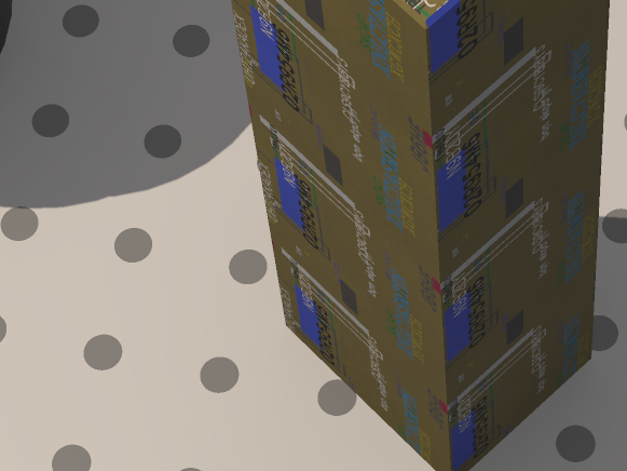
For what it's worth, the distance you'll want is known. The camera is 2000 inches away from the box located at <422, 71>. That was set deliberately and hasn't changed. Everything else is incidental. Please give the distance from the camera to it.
It looks closer to 17.5 inches, so I'd double-check that 2000 inches.
